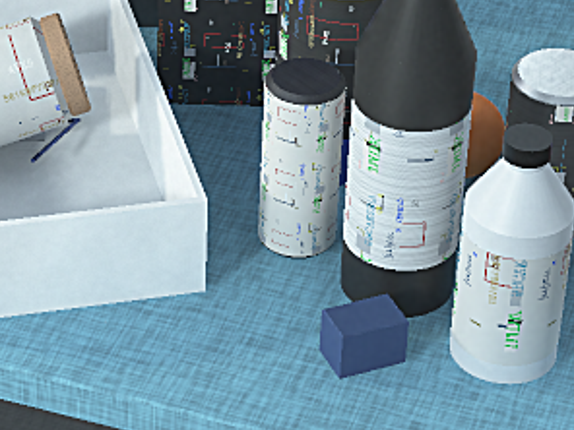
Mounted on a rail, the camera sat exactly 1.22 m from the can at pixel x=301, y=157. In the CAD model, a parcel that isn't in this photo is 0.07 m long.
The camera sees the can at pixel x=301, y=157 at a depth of 1.22 m.
